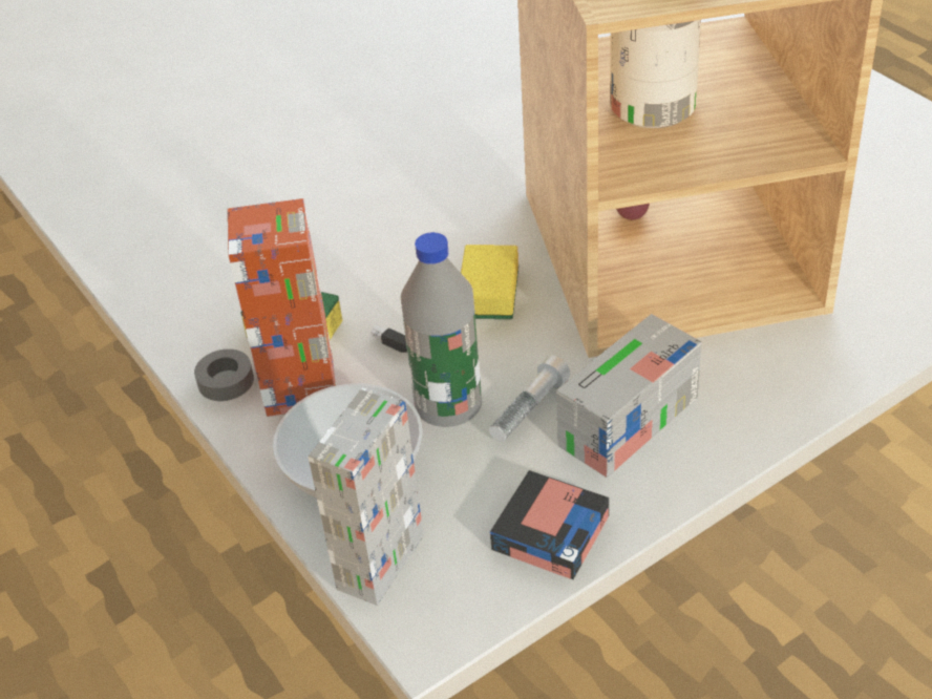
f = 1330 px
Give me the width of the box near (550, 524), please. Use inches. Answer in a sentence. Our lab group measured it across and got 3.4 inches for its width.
The physical width of the box near (550, 524) comes out to 3.4 inches.
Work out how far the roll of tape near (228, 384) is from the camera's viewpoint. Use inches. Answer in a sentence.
In camera coordinates, the roll of tape near (228, 384) has a depth of 52.5 inches.
